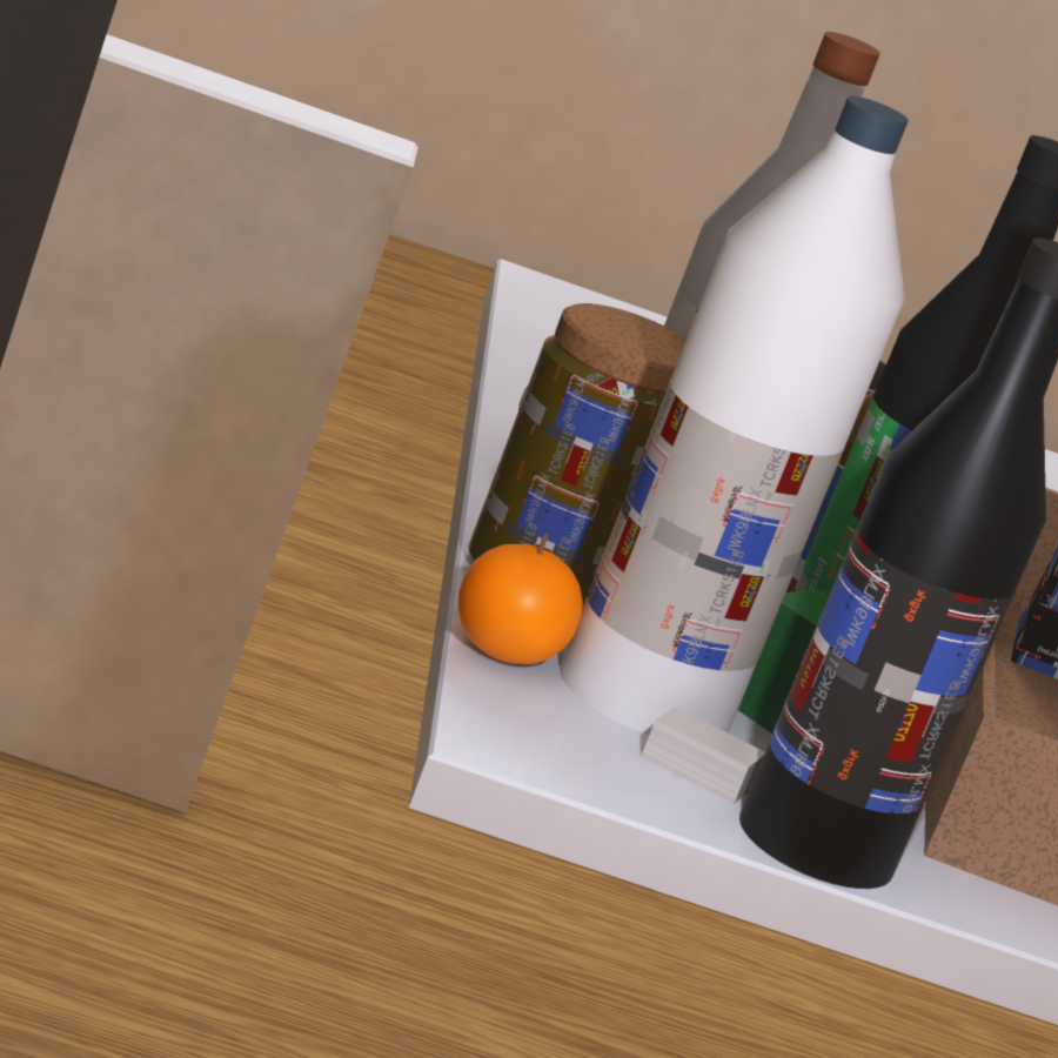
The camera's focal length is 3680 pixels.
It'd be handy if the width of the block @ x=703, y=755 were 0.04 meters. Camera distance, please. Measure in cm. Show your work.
True span ≈ 2.9 cm
Endpoints: (689, 781), (716, 728)
Span in pixels = √((716 - 689)² + (781 - 728)²) = 59 px
Depth = focal length × true span / span in pixels = 3680 × 2.9 / 59 = 180.9 cm
